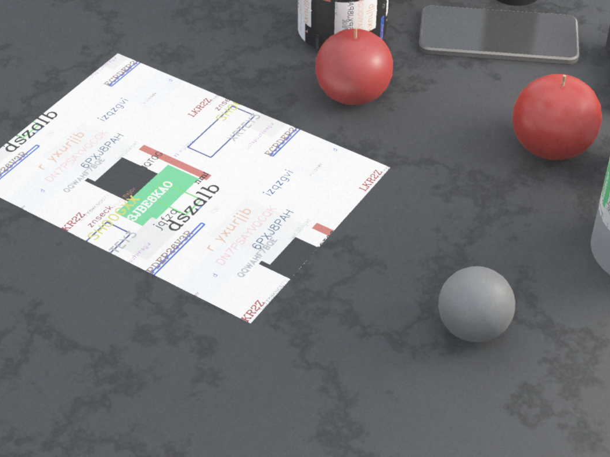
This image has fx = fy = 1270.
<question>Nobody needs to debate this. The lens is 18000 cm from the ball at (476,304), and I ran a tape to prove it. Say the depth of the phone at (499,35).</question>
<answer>~120.5 cm.</answer>
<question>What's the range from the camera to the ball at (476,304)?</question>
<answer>Roughly 90.7 cm. The 18000 cm figure must have the wrong number or unit.</answer>
